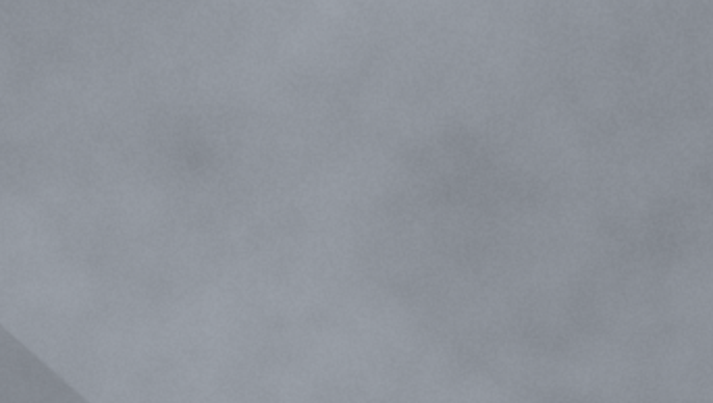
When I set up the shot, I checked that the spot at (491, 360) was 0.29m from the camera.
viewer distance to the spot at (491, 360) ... 0.29m
